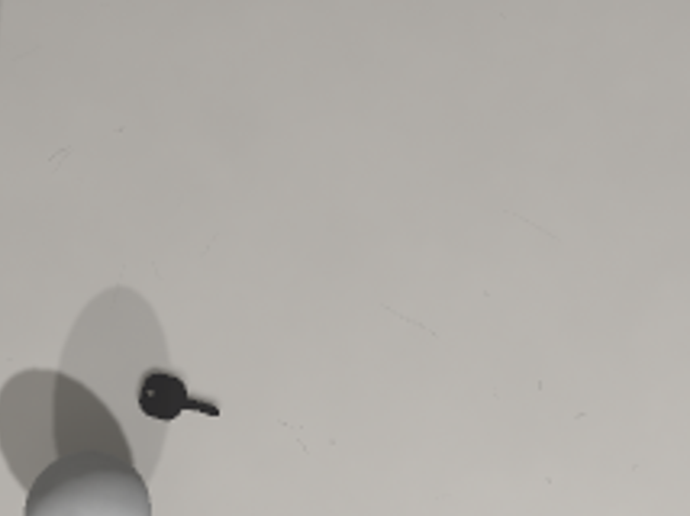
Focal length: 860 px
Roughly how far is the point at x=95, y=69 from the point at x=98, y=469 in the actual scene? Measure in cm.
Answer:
22.9 cm
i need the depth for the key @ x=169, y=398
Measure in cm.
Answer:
48.4 cm
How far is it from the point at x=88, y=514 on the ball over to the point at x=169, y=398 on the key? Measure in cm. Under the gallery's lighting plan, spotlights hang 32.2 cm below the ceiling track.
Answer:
8.7 cm
